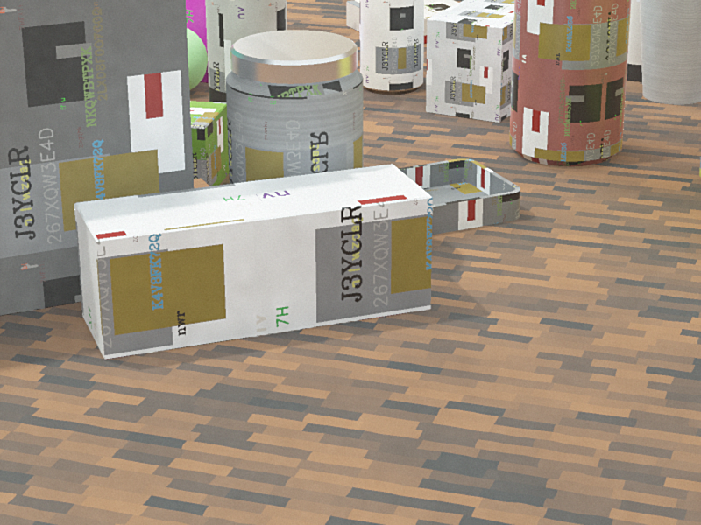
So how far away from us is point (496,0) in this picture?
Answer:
51.6 in
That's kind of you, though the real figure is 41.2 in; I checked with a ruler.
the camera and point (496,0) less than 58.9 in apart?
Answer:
yes
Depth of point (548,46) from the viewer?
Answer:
35.4 in
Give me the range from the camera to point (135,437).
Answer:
24.7 in
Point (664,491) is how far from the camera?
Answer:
23.2 in
